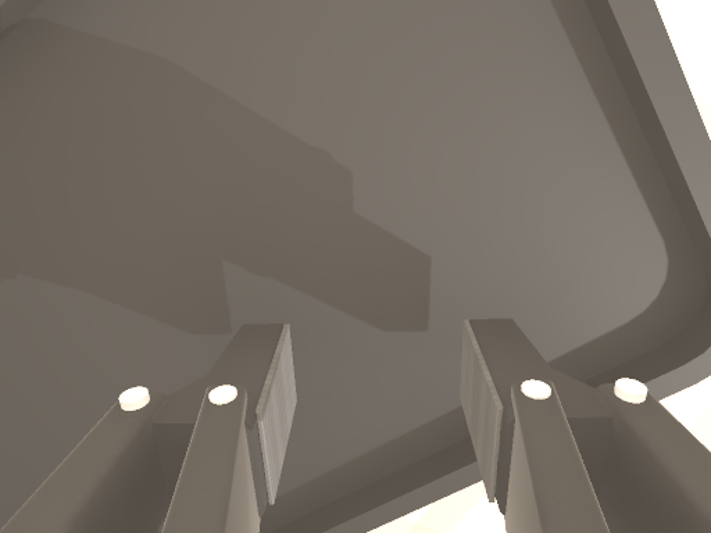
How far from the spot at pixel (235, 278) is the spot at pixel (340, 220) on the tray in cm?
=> 3.1
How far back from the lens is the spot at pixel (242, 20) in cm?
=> 9.9
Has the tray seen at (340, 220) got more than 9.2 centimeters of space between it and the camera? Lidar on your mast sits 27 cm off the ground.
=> yes
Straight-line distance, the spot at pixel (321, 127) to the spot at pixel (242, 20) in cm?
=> 2.6
